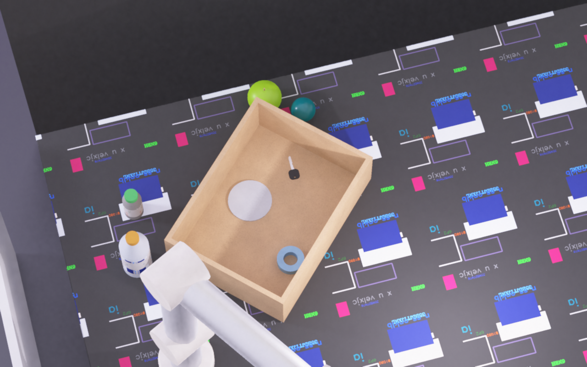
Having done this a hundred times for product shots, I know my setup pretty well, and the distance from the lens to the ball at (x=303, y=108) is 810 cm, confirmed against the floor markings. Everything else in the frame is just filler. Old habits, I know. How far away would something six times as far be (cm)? Going by the figure you gave, it's 4860 cm.
